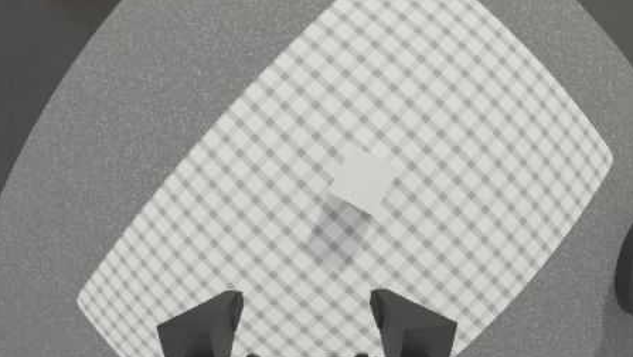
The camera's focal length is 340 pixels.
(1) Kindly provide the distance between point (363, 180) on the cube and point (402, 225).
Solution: 1.8 in
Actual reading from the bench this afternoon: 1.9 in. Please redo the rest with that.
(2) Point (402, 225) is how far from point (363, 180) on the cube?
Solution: 1.9 in
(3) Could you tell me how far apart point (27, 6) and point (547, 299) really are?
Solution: 90.5 in
